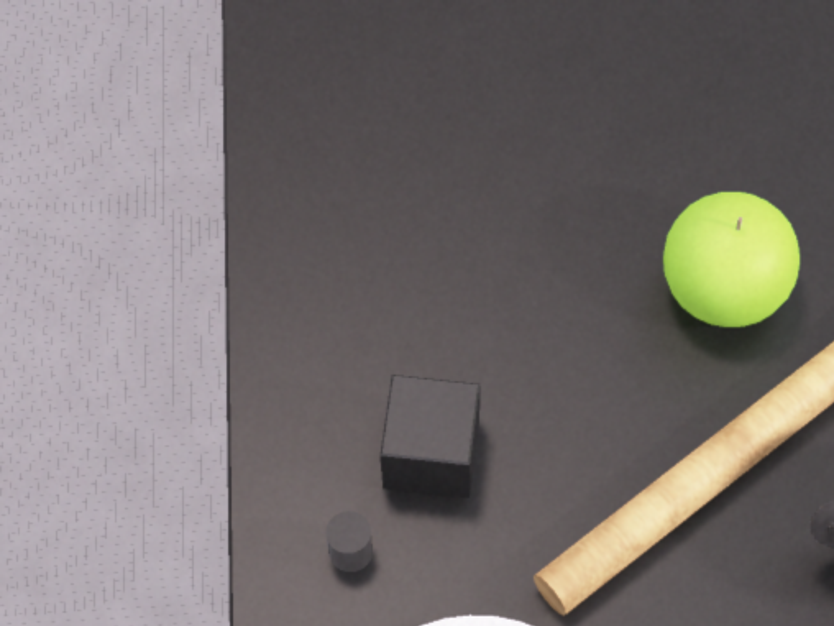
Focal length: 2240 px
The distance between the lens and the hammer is 115 centimetres.
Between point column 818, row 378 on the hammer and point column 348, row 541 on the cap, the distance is 25 centimetres.
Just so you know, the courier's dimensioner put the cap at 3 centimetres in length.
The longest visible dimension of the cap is 3 centimetres.
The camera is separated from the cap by 109 centimetres.
